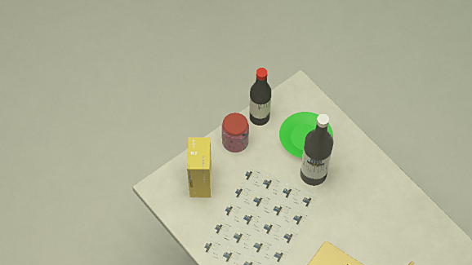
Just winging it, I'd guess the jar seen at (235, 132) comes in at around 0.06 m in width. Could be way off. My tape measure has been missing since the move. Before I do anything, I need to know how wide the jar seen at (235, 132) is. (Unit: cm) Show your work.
Depth ≈ 241.9 cm
Edge pixels: (222, 132), (248, 132)
Apparent span = 248 − 222 = 26 px
Focal length ≈ 880 px
Physical span = depth × apparent span / focal length = 241.9 × 26 / 880 = 7.1 cm
